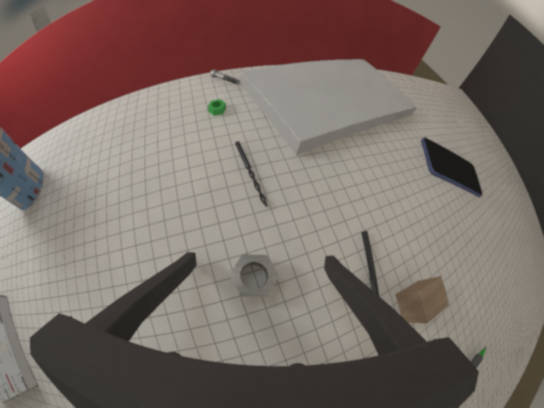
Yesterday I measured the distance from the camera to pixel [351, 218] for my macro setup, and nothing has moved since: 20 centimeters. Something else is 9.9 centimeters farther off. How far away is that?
29.9 centimeters.
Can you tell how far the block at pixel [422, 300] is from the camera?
13.7 centimeters.
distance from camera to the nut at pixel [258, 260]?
15.7 centimeters.
